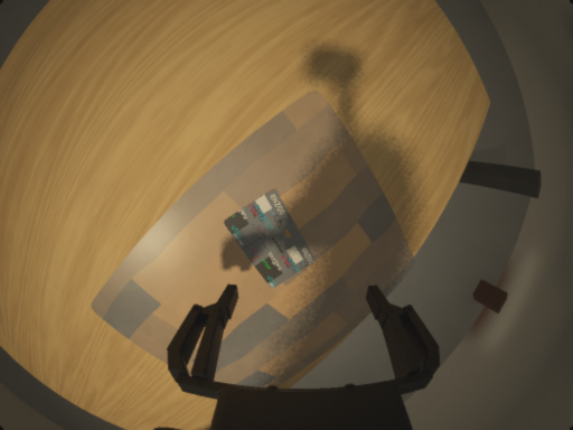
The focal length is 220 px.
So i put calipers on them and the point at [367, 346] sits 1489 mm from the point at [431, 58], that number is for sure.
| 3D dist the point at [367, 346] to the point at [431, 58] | 1489 mm |
